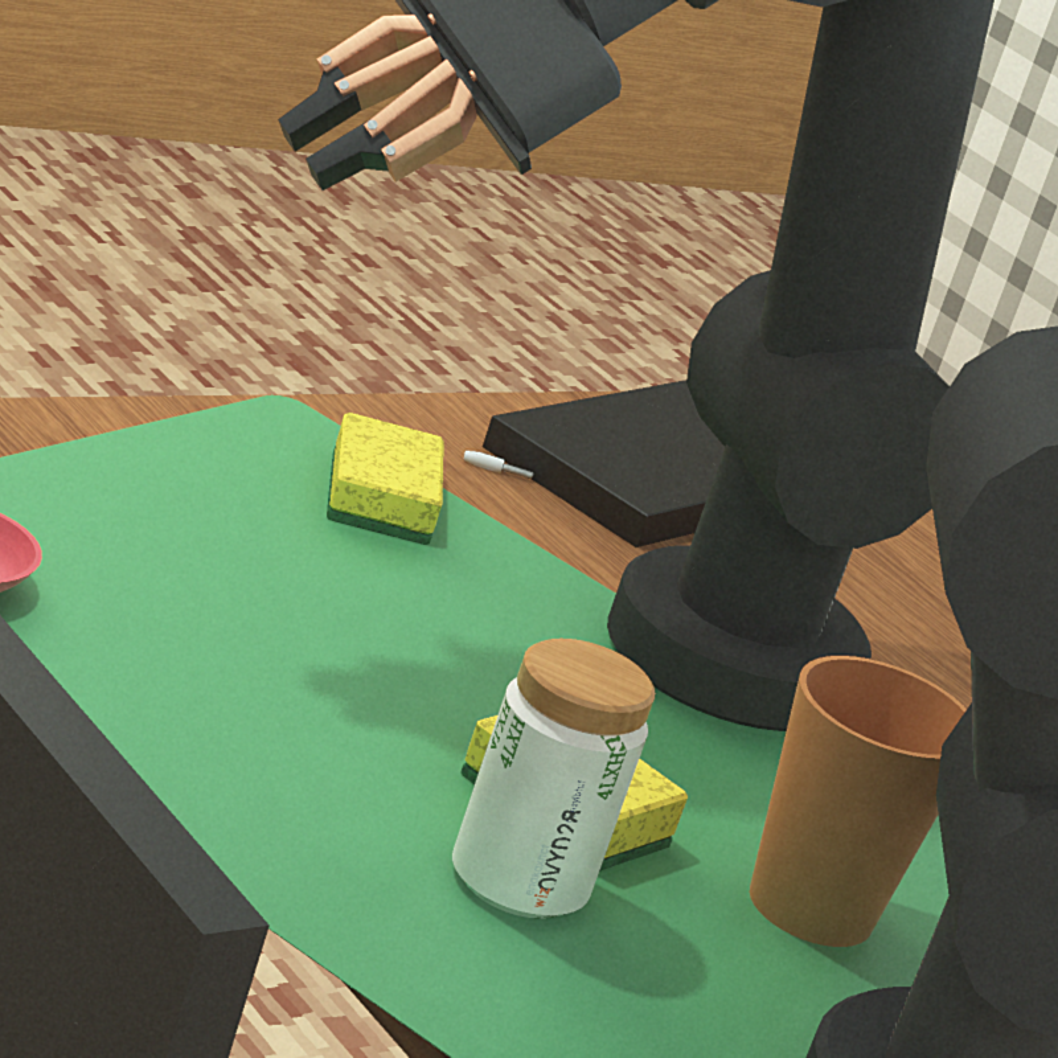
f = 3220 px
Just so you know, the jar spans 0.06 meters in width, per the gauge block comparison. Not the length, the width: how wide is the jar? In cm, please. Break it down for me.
Physical size = 6.0 cm, as given
No estimate is needed, so the answer is 6.0 cm.
